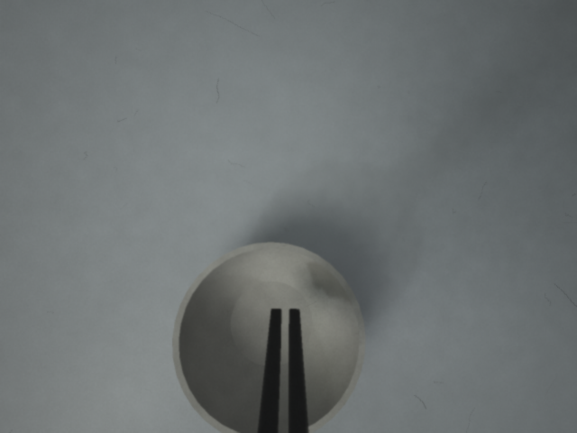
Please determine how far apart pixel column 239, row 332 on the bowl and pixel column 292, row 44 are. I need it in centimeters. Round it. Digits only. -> 18
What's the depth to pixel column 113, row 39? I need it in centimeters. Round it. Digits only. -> 18
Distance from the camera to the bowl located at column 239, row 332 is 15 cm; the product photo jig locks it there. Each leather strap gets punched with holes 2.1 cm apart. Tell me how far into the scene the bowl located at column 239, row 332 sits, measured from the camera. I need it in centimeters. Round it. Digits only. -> 15
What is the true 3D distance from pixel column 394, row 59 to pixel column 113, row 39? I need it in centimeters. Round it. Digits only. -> 18
